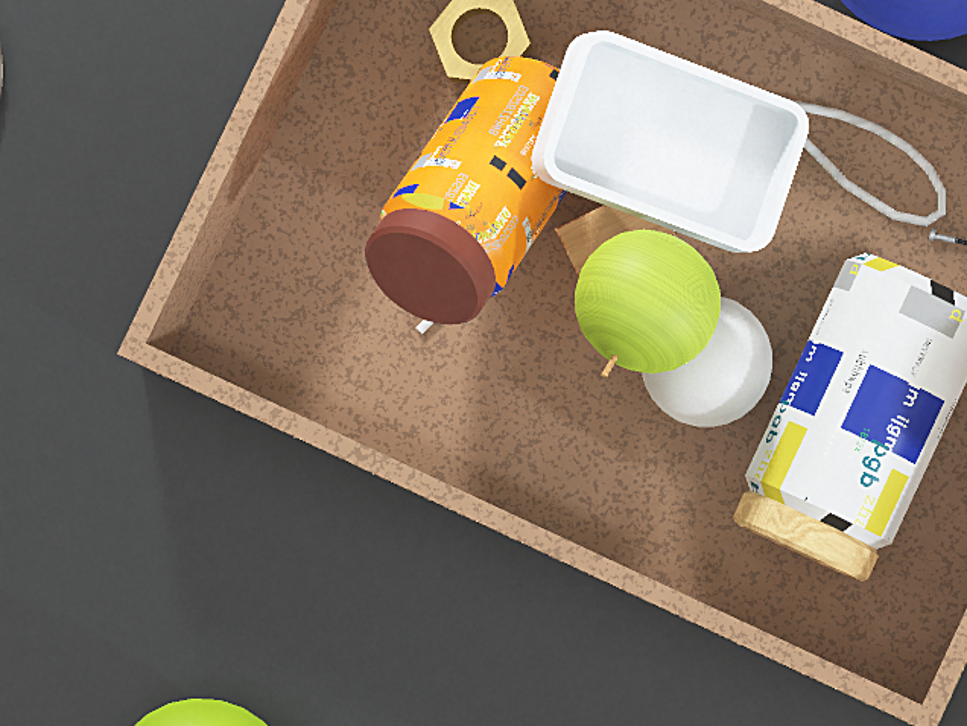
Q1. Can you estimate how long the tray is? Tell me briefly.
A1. close to 0.4 ft

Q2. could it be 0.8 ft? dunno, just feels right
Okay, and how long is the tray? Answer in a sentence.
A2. It comes to about 0.4 ft.

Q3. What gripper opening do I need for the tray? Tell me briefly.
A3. About 0.2 ft across.

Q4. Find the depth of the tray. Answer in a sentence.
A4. The tray sits about 8.2 ft away.

